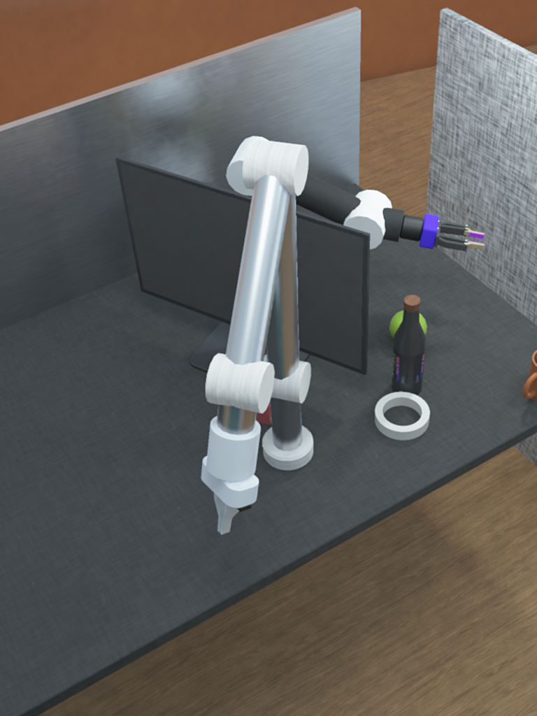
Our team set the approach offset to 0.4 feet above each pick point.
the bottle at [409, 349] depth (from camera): 6 feet.
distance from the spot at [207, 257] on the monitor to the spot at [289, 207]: 1.6 feet.
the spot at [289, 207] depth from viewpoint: 4.7 feet.
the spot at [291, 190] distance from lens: 4.6 feet.
